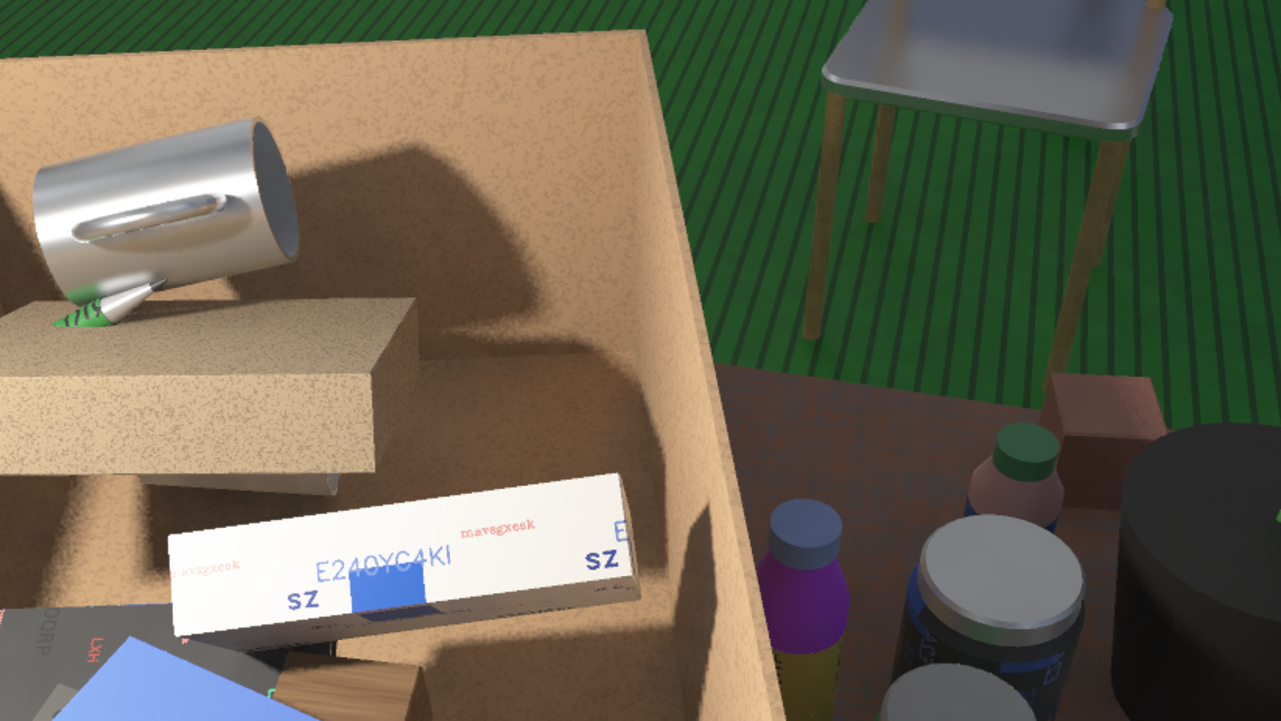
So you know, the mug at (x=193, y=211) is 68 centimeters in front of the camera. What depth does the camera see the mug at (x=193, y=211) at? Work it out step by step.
Depth ≈ 68.0 cm, as given
No estimate is needed, so the answer is 68.0 cm.
